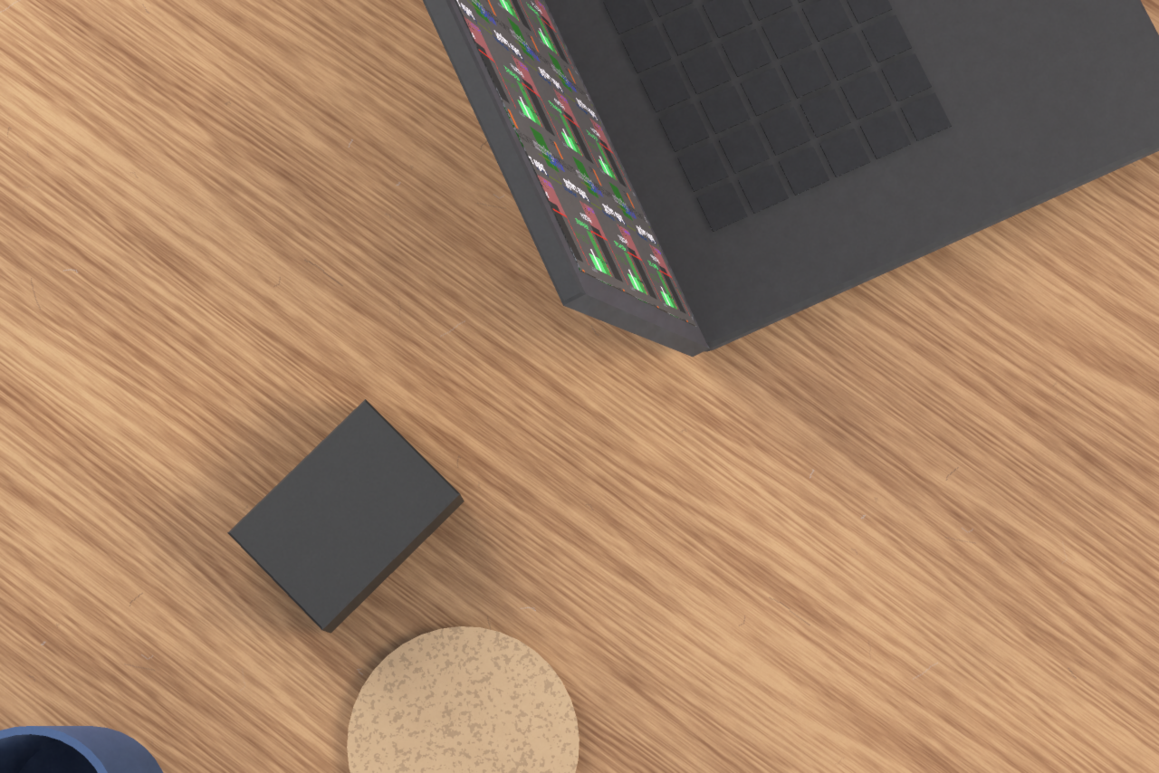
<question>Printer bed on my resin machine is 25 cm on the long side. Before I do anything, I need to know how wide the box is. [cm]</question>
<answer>7.6</answer>
